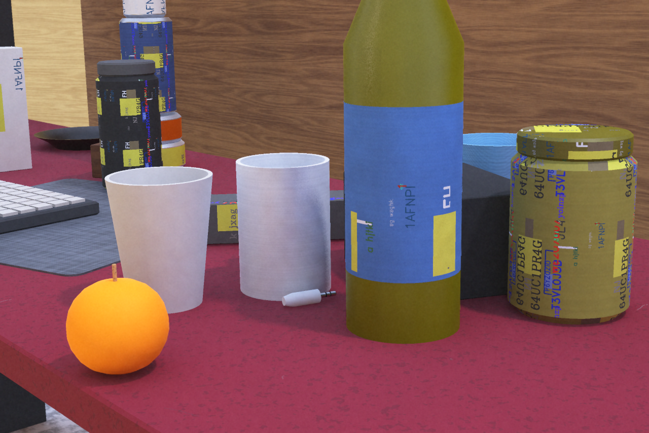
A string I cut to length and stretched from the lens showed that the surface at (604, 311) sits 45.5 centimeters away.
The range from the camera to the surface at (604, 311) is 45.5 centimeters.
